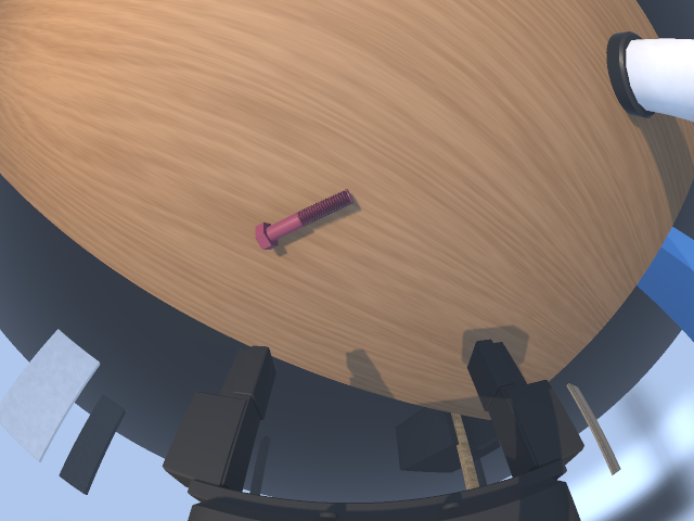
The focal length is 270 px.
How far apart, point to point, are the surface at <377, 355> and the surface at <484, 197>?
19cm
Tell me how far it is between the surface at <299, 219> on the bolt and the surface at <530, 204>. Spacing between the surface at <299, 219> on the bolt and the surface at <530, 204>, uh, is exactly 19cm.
19cm
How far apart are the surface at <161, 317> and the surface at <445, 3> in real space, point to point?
154cm
